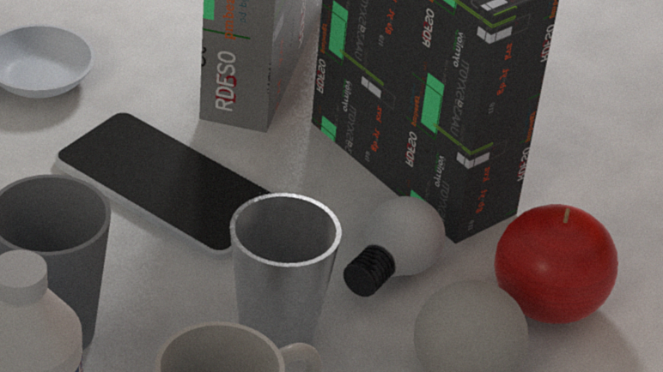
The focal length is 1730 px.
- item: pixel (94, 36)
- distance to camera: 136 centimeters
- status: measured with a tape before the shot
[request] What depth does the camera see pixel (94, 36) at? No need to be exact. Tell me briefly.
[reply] The camera is 136 centimeters from pixel (94, 36).
